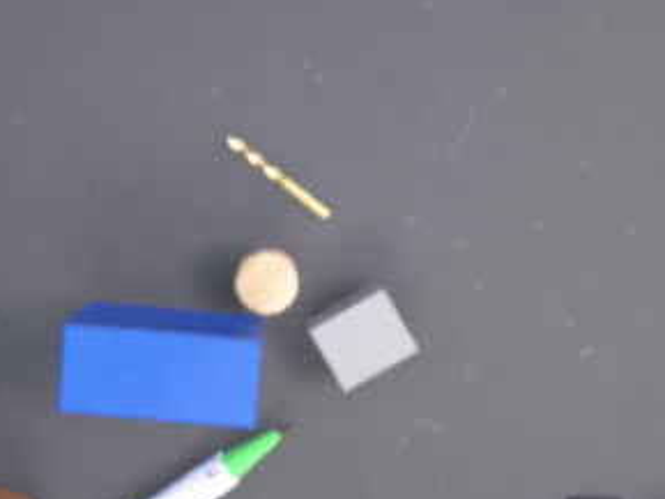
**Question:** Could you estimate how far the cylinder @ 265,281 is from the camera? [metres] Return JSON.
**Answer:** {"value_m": 0.352}

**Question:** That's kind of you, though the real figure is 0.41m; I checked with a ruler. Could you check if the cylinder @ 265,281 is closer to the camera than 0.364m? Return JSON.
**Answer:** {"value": false}

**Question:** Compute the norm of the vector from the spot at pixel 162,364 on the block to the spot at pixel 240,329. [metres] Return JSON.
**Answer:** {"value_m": 0.043}

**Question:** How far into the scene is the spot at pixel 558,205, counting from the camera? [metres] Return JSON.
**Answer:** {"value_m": 0.447}

